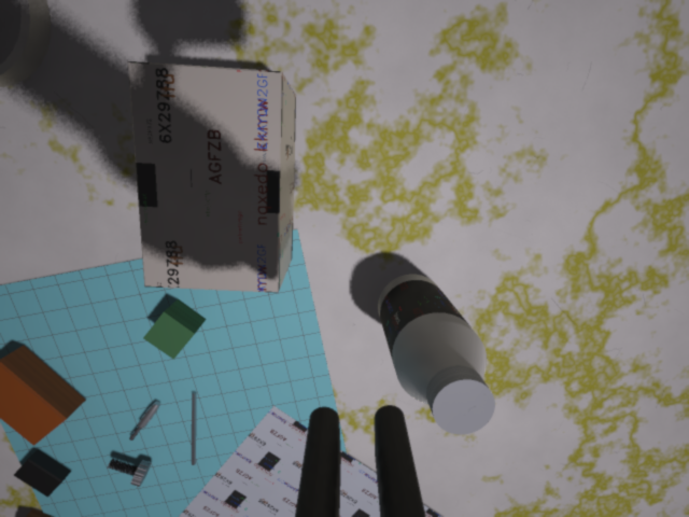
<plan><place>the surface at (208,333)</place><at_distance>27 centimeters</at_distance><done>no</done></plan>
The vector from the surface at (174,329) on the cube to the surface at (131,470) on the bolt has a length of 14.7 centimeters.
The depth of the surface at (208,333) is 31.3 centimeters.
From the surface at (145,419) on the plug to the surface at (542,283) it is 34.1 centimeters.
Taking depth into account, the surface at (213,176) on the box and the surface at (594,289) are 29.8 centimeters apart.
